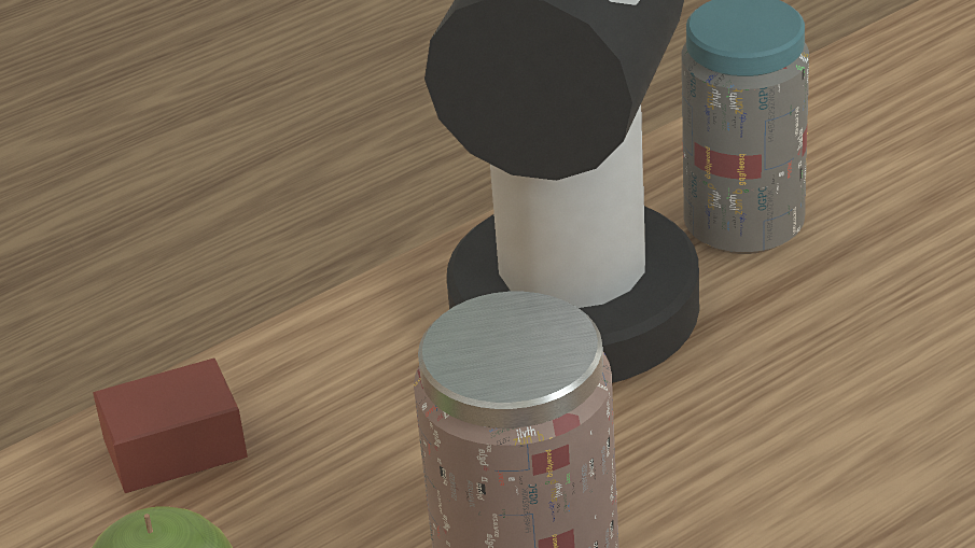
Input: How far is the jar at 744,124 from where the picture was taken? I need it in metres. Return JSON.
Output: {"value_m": 1.269}
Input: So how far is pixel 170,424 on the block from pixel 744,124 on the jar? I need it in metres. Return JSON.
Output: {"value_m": 0.352}
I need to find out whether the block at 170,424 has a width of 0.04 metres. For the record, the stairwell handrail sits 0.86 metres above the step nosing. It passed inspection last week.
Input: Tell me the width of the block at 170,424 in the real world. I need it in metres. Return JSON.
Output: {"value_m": 0.069}
